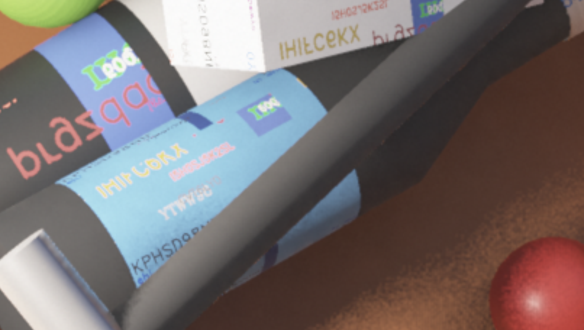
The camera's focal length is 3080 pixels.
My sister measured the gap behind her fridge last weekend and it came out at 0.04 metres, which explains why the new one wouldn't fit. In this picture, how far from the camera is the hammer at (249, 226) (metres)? 1.23 metres
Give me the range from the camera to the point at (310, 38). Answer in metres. 1.27 metres
